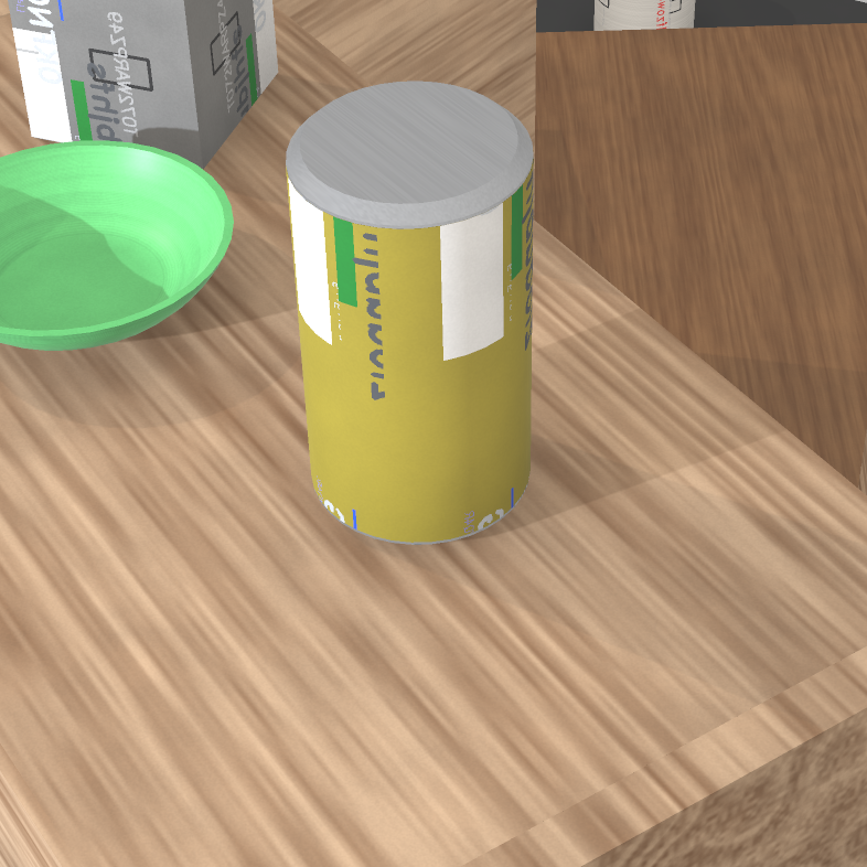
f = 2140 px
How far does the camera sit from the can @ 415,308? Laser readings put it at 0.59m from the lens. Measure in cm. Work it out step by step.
Distance from the camera ≈ 59.0 cm, as given
Answer: 59.0 cm
